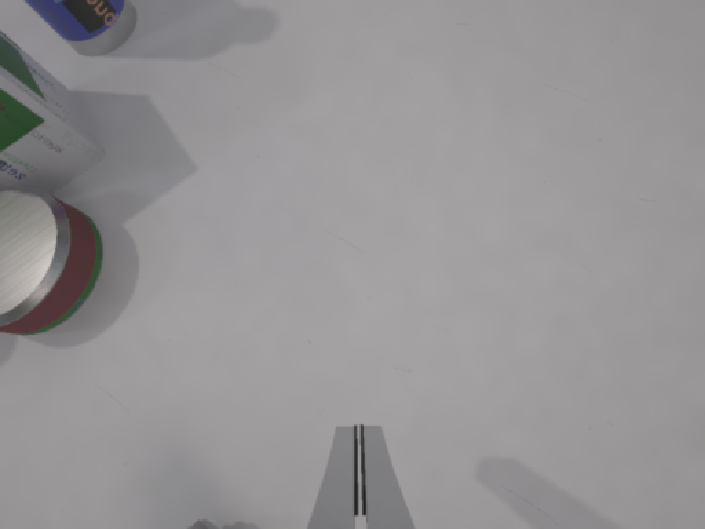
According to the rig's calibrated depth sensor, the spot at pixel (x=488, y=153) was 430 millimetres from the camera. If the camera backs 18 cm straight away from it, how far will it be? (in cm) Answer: 61 cm.
